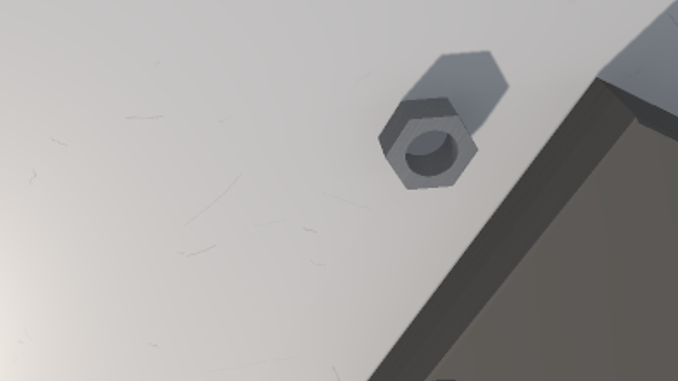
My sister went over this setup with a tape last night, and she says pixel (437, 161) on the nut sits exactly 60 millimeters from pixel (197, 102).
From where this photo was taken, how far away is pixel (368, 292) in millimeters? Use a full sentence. The distance from the camera to pixel (368, 292) is 222 millimeters.
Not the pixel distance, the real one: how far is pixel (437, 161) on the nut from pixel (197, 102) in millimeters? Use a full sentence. In the real scene, pixel (437, 161) on the nut and pixel (197, 102) are separated by 60 millimeters, point to point.
